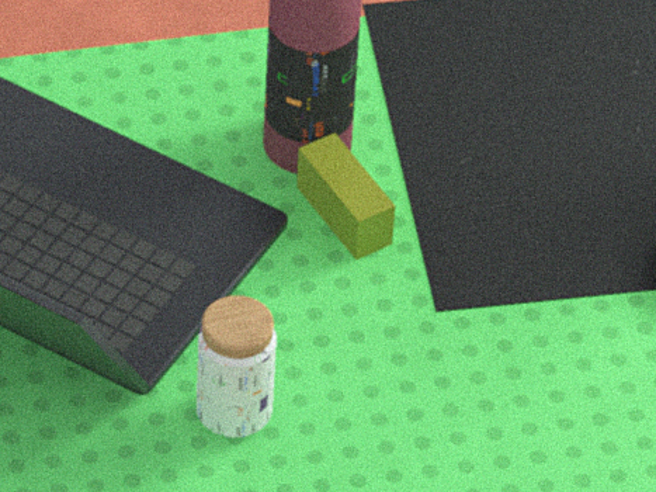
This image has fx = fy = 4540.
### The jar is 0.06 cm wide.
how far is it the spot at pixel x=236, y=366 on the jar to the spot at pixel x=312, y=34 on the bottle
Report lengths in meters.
Roughly 0.31 m

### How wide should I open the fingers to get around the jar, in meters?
Roughly 0.06 m. The 0.06 cm figure must have the wrong number or unit.

